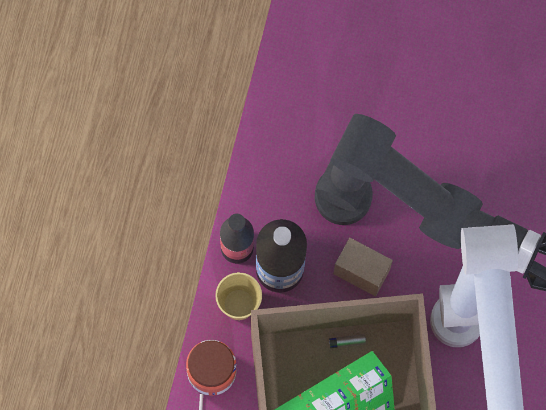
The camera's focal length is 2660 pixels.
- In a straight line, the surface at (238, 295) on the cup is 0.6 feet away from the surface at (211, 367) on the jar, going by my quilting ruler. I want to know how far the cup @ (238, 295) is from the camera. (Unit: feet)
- ~16 feet.
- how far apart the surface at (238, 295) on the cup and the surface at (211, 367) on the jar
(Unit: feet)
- 0.6 feet.
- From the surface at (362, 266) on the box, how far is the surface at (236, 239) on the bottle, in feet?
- ~0.8 feet.
